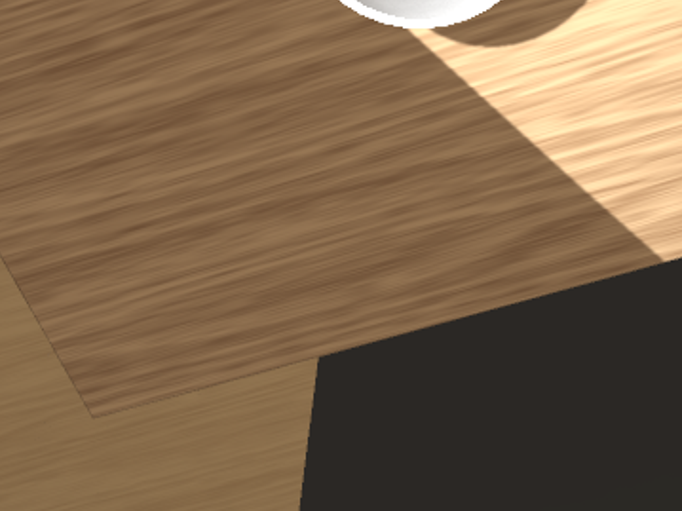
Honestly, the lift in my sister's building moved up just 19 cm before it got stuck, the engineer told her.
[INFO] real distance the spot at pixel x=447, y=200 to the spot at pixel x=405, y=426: 48 cm.
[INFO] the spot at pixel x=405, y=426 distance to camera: 92 cm.
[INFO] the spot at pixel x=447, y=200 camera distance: 48 cm.
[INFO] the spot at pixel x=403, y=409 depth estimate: 94 cm.
